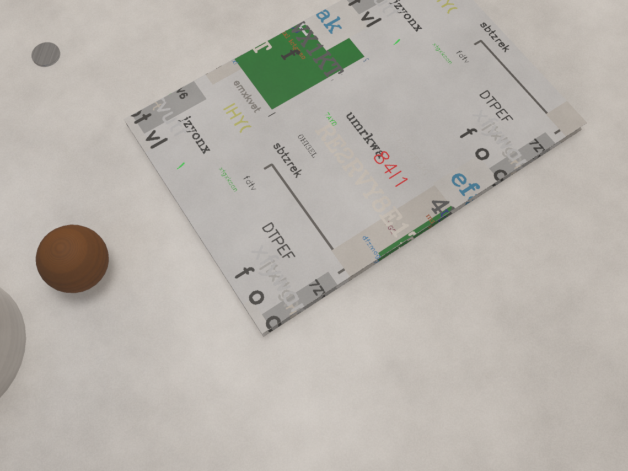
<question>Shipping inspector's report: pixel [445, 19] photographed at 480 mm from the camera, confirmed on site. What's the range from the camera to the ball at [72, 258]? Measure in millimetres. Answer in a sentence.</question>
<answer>The ball at [72, 258] is at a depth of 383 mm.</answer>
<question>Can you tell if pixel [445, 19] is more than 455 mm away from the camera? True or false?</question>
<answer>True.</answer>
